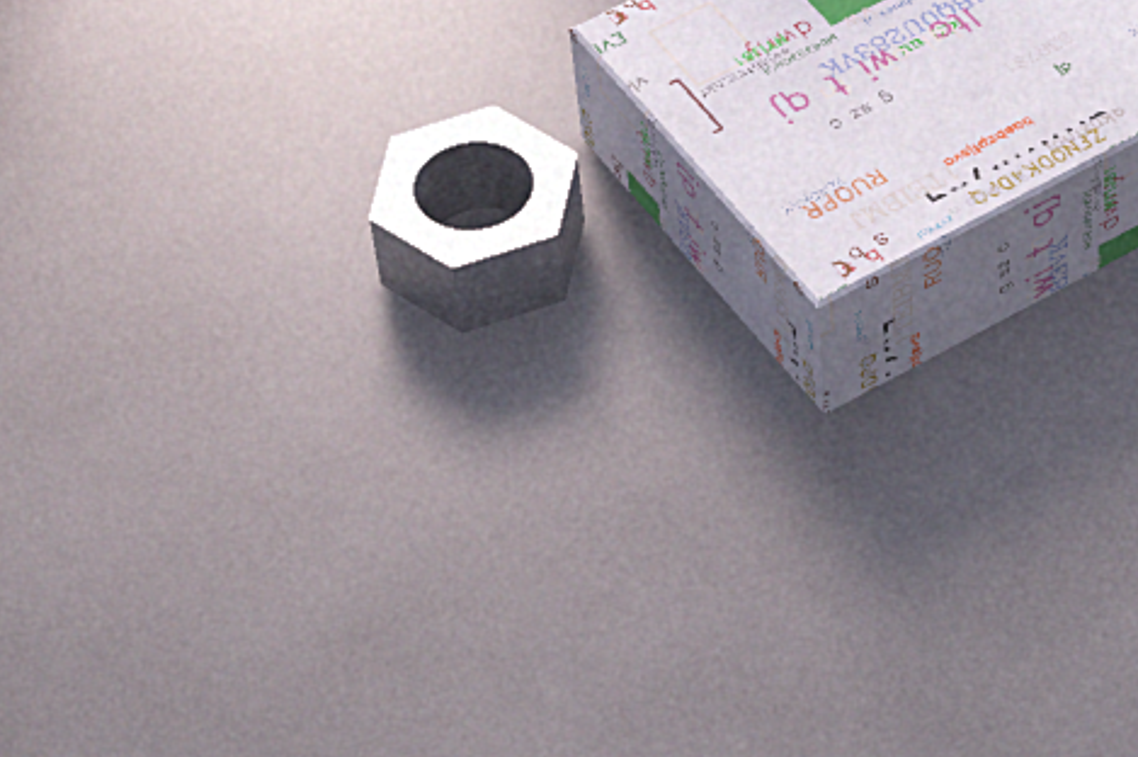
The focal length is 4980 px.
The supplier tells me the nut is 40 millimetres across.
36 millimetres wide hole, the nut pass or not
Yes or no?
no

